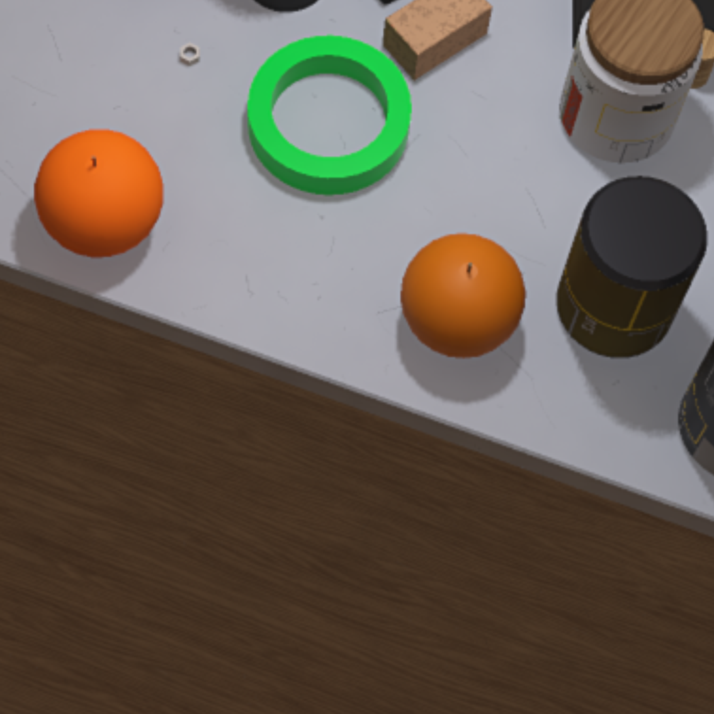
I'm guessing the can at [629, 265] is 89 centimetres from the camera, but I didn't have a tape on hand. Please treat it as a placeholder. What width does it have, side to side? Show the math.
Distance from the camera ≈ 113.6 cm
Opposite edges: (573, 240), (684, 292)
Size in pixels = sqrt((684 - 573)^2 + (292 - 240)^2) = 123 px
Focal length ≈ 1970 px
Actual size = distance from the camera * size in pixels / focal length = 113.6 * 123 / 1970 = 7.1 cm
